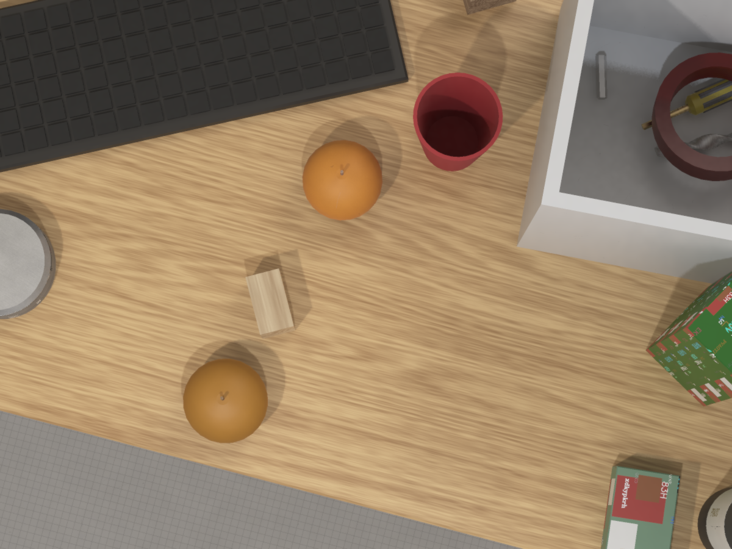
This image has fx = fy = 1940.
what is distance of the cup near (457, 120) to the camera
1.57m
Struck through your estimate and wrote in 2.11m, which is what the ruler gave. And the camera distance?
2.11m
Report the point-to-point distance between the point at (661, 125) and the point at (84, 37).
0.63m
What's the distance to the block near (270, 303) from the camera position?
2.04m
